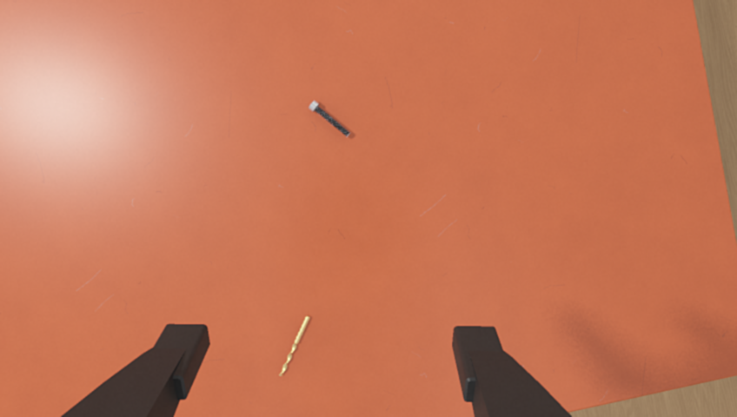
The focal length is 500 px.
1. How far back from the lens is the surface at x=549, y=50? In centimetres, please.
Somewhere near 37.4 centimeters.
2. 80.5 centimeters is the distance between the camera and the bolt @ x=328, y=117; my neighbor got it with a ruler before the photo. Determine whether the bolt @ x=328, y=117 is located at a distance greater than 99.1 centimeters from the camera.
No
